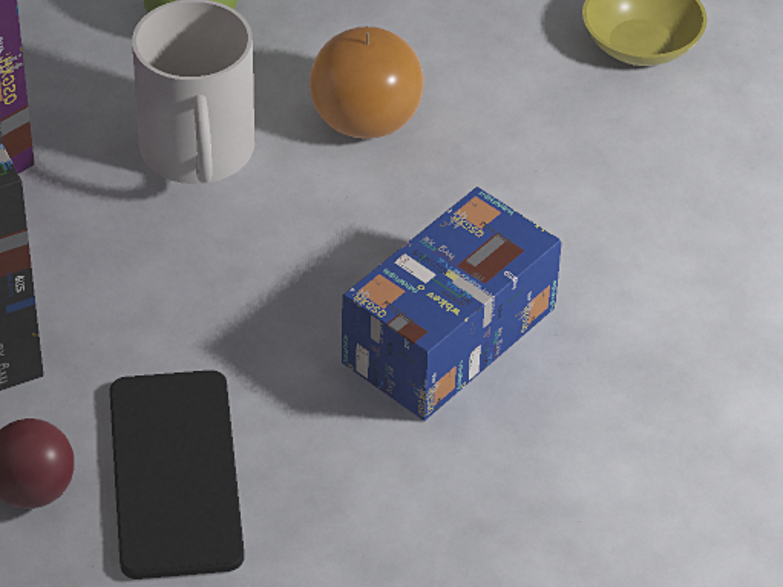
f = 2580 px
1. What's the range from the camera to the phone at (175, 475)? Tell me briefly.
165cm from the camera.
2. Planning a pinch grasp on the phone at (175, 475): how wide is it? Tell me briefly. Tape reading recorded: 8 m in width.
I think there's been a mix-up: it looks like 8cm, not 8 m.
